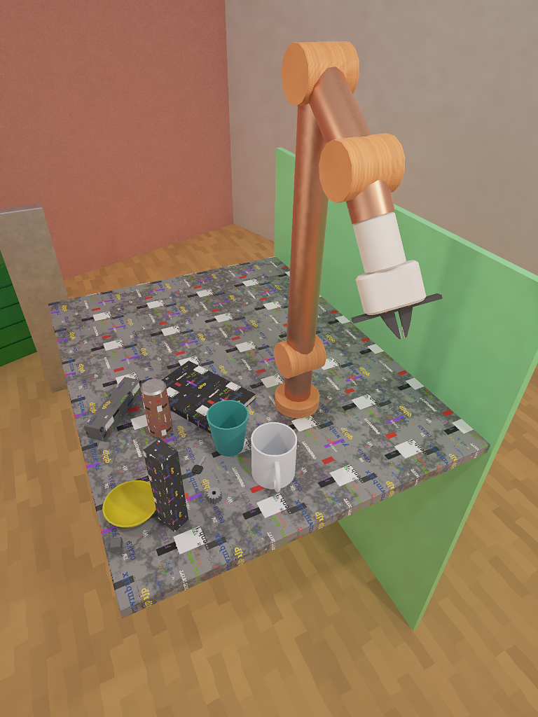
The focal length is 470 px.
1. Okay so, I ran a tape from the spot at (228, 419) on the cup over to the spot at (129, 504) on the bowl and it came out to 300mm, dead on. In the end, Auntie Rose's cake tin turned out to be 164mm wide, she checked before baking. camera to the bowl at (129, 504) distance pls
Approx. 1035mm
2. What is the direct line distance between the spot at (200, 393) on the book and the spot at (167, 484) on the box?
Approx. 436mm
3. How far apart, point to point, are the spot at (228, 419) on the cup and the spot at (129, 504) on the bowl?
300mm
